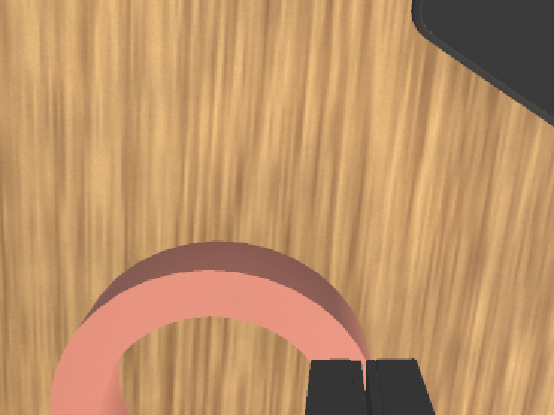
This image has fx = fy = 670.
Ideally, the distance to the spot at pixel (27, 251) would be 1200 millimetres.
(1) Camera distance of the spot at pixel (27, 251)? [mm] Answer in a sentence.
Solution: It's 234 millimetres away.
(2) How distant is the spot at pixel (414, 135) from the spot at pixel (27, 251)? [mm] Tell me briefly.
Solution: approx 136 millimetres
